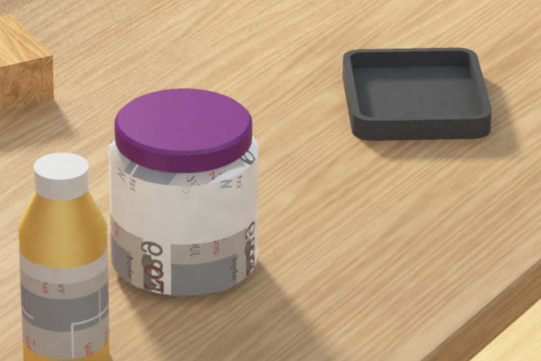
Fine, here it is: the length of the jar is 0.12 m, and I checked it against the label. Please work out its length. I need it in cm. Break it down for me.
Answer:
Physical size ≈ 12.0 cm (given)
So the length is 12.0 cm.
